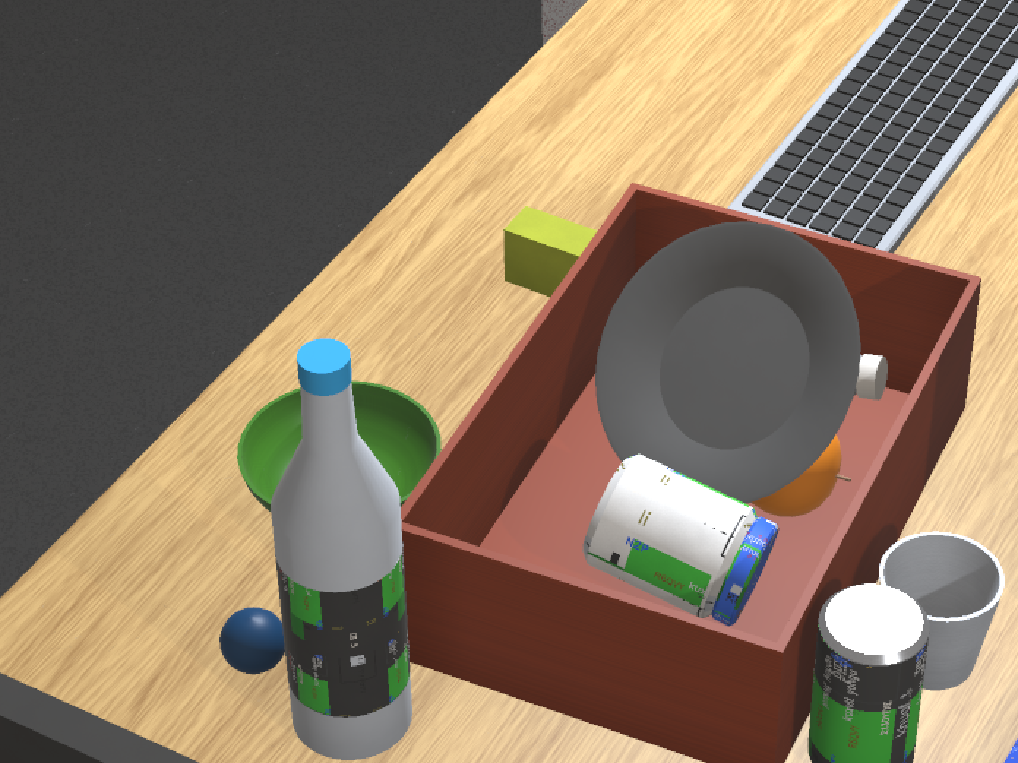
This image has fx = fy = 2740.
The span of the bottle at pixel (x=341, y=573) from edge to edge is 0.07 m.
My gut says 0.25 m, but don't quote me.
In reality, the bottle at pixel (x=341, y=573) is 0.07 m wide.
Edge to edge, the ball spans 0.04 m.
